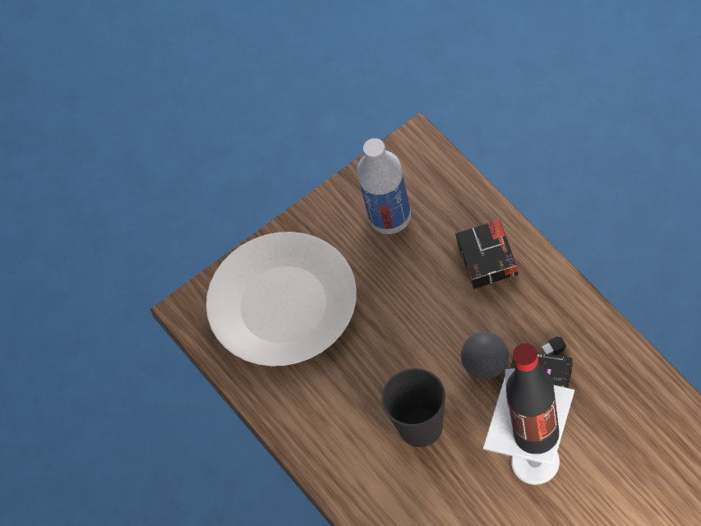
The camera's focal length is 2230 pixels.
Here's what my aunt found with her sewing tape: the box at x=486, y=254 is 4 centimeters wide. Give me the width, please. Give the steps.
Actual span ≈ 4.0 cm (given)
There's nothing to calculate: the width is 4.0 cm.
